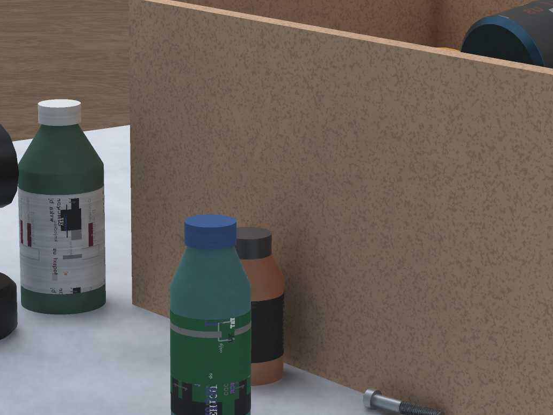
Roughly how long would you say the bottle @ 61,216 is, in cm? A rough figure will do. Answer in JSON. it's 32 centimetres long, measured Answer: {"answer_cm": 32}
